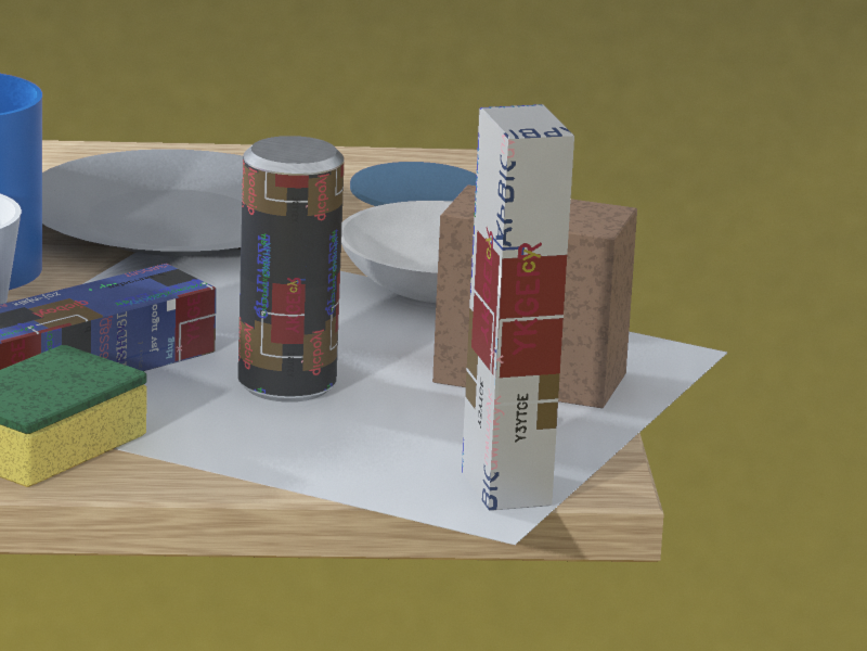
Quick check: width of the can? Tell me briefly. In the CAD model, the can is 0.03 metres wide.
0.03 metres wide.
